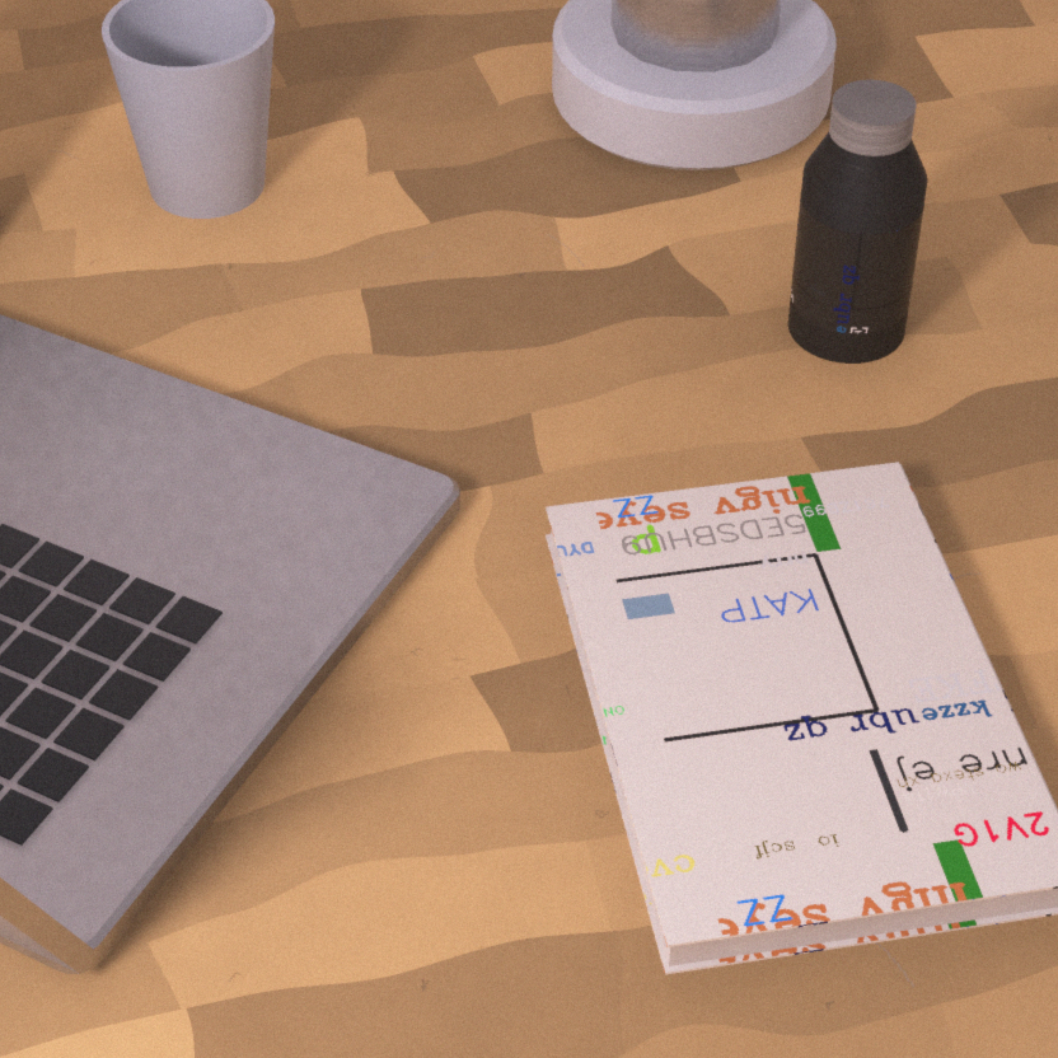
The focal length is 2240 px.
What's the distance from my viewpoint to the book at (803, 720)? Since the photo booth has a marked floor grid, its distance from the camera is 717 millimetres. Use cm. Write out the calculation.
Distance from the camera ≈ 71.7 cm (given)
Answer: 71.7 cm
